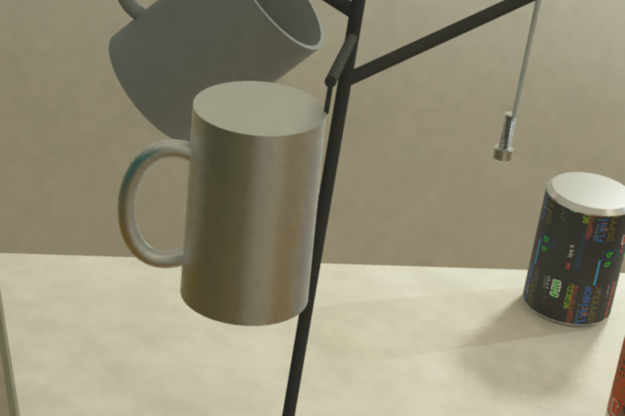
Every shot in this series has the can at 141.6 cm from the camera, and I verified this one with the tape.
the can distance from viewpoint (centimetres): 141.6
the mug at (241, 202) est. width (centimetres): 8.6
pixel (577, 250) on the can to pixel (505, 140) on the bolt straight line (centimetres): 30.2
